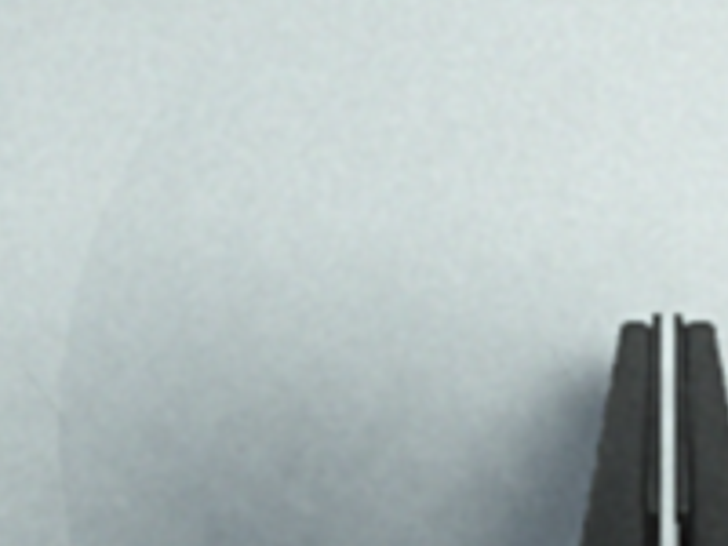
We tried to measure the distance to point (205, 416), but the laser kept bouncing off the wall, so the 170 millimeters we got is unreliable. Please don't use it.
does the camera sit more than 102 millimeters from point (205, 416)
yes
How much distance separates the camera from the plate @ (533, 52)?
120 millimeters
